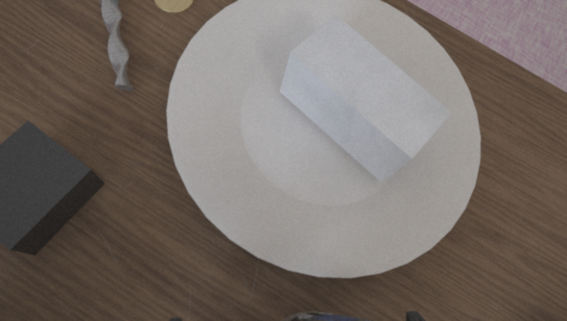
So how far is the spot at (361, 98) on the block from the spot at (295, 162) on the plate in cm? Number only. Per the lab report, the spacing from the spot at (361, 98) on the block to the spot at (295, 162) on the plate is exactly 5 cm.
5
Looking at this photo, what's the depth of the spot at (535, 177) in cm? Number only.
22.8
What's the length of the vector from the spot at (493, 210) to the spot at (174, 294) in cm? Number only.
17.6
